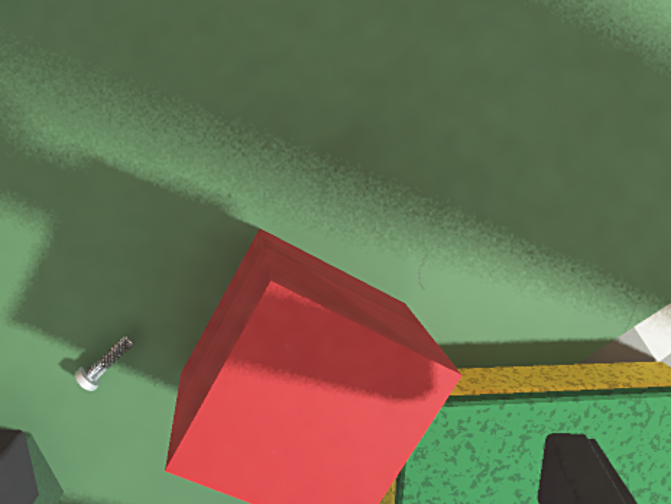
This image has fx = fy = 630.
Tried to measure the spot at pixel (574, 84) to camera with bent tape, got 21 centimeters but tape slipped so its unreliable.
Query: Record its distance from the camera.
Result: 18.8 centimeters
